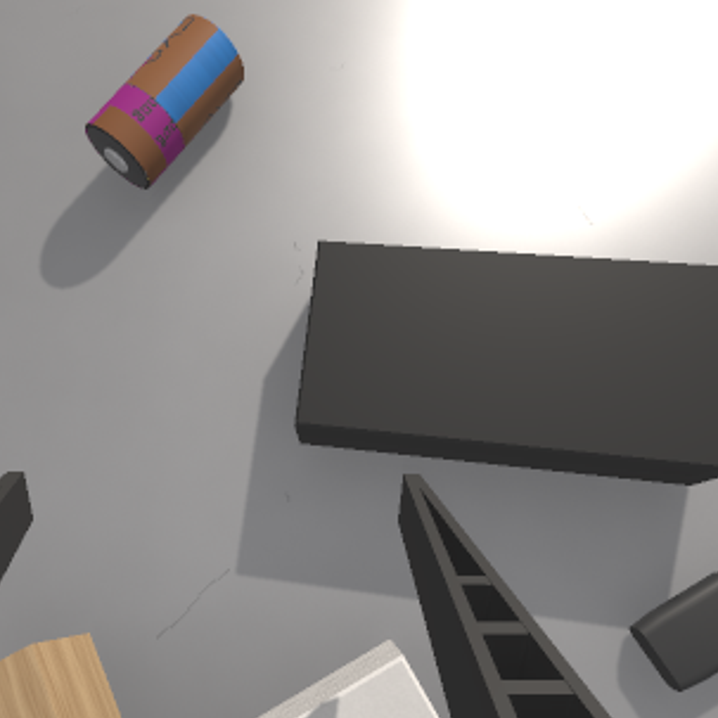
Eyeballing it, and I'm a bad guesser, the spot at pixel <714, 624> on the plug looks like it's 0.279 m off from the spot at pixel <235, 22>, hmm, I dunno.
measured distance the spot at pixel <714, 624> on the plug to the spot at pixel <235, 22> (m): 0.238
